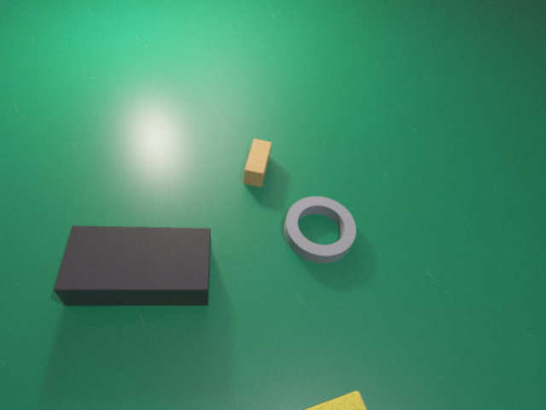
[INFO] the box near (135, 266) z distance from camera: 0.54 m
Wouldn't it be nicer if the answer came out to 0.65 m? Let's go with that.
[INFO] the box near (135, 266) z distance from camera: 0.54 m
